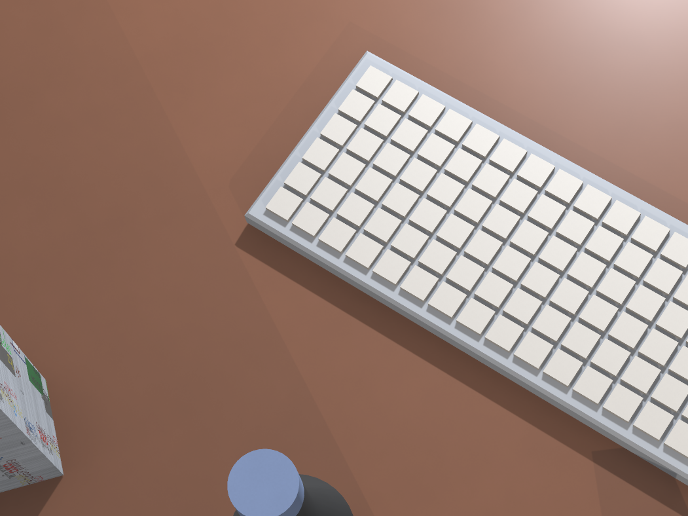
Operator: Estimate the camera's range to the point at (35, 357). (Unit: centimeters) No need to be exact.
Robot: 96 cm
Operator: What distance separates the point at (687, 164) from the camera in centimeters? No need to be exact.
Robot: 97 cm
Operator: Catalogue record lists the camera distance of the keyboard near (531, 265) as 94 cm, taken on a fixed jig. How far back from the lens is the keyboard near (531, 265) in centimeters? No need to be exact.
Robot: 94 cm
